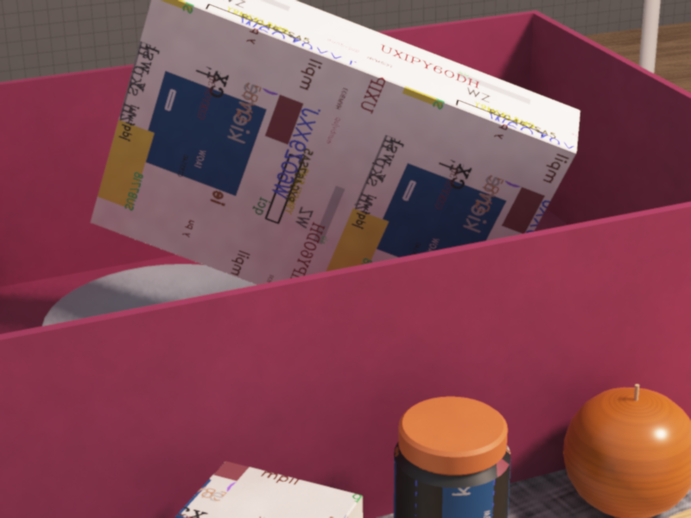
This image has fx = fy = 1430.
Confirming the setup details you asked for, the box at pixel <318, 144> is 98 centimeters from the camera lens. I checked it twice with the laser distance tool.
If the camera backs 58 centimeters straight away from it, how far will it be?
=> 156 centimeters
